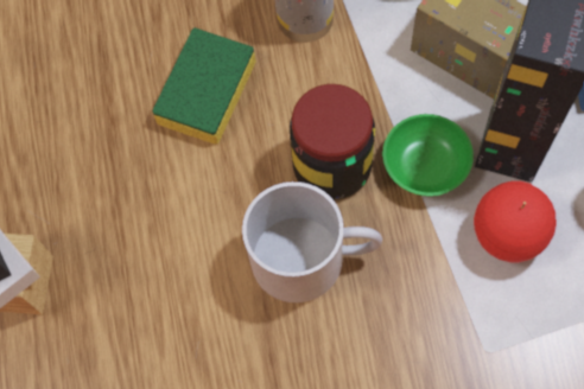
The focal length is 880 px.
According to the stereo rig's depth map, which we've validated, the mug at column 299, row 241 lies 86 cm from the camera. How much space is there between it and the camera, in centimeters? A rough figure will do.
86 cm
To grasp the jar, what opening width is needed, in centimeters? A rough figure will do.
around 8 cm
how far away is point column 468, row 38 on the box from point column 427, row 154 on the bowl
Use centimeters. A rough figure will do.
around 12 cm
